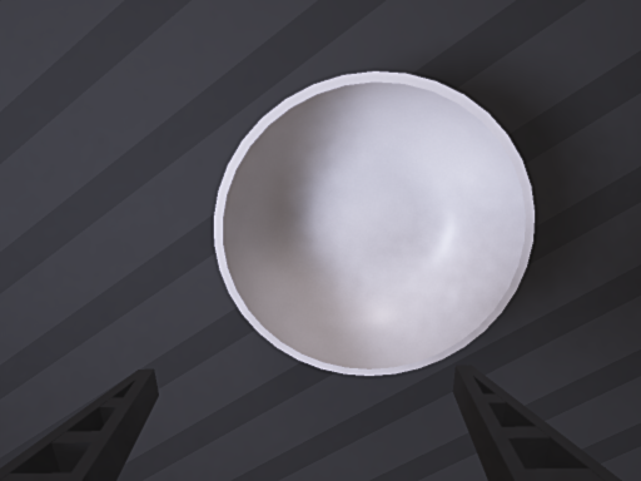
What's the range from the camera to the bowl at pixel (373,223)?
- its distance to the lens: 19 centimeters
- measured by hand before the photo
19 centimeters.
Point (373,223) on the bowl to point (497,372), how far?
Approximately 10.7 centimeters.
